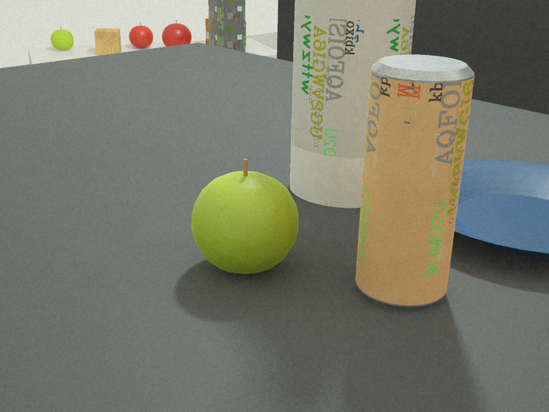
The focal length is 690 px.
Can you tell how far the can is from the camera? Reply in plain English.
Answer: Its depth is about 0.356 m.
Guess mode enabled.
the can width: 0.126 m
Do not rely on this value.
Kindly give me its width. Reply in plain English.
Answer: The can: about 0.051 m.
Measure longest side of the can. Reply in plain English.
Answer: Maybe 0.138 m.
